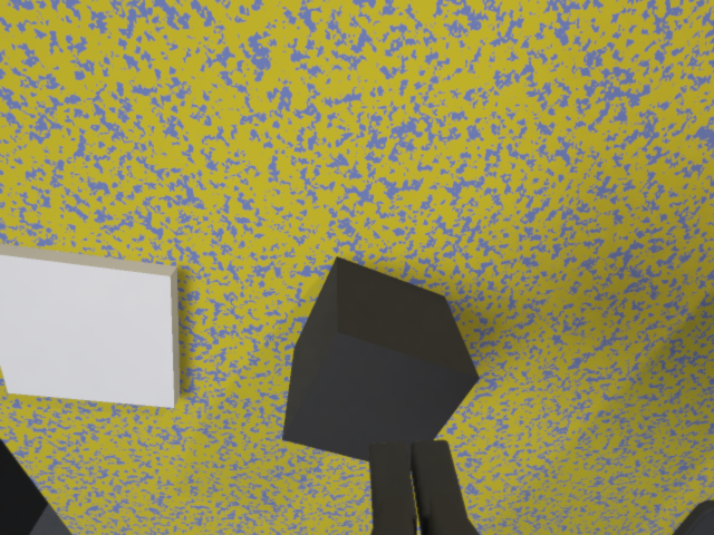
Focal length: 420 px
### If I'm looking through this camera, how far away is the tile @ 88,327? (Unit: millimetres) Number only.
213

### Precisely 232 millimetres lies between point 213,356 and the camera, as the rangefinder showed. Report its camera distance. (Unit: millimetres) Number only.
232

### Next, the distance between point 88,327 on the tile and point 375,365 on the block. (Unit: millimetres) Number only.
146

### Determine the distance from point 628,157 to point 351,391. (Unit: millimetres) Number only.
160

